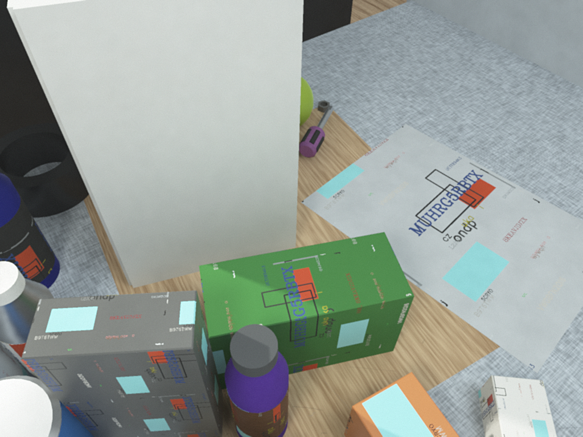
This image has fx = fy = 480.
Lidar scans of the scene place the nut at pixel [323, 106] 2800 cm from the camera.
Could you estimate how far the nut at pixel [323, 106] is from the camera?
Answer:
2800 cm can't be right. It looks like about 69.5 cm.
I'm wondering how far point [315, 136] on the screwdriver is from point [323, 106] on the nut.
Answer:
10.2 cm.
